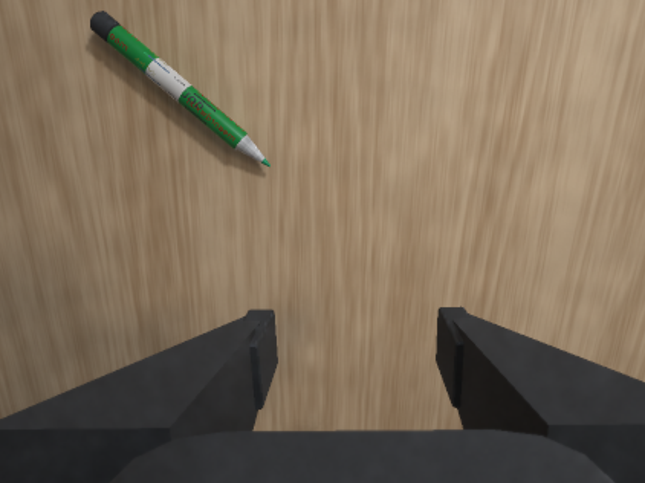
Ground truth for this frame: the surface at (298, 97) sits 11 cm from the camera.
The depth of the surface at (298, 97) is 11 cm.
